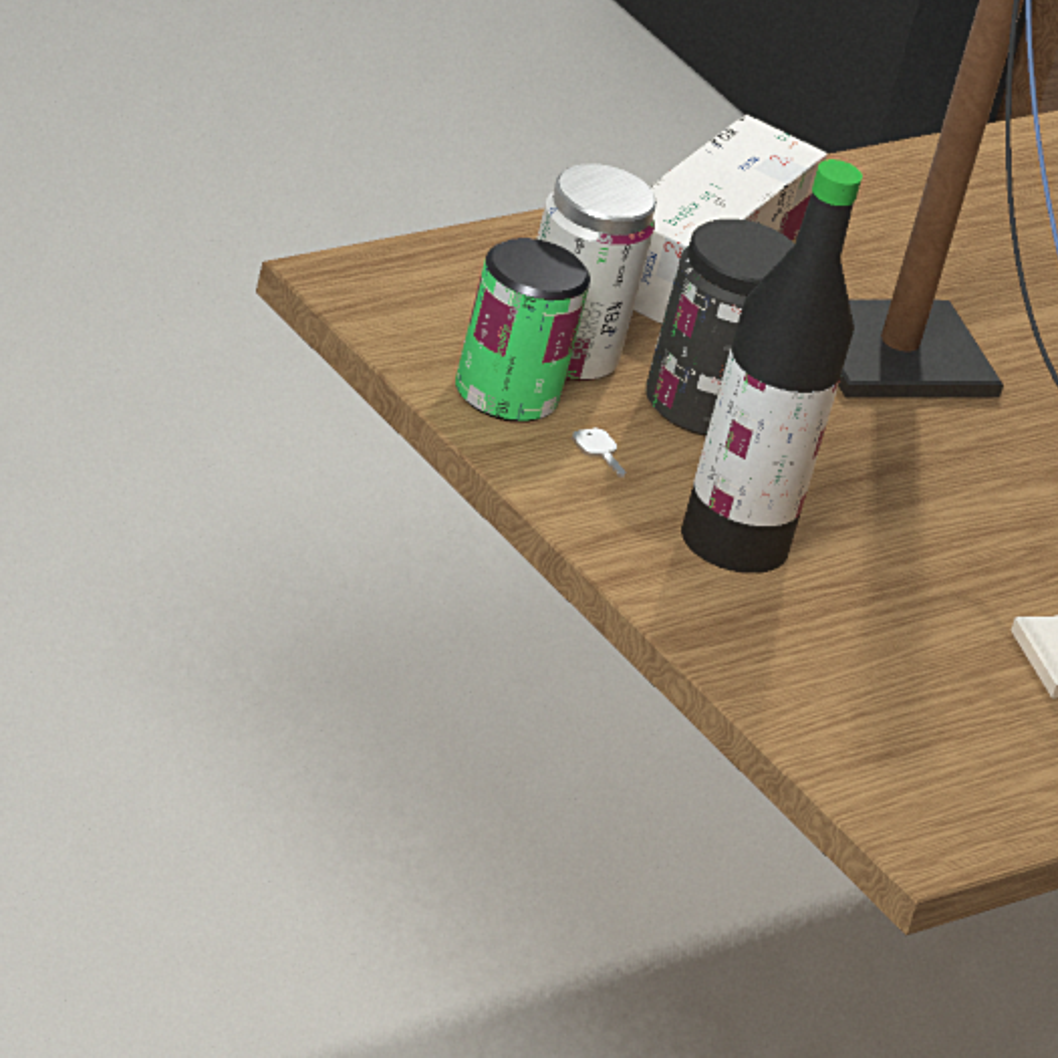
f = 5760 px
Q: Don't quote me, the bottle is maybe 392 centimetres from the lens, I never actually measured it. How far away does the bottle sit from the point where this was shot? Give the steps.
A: True span ~ 7.3 cm
Endpoints: (732, 350), (837, 380)
Apparent span = sqrt((837 - 732)**2 + (380 - 350)**2) = 109 px
Distance from the camera = focal length * true span / apparent span = 5760 * 7.3 / 109 = 385.8 cm
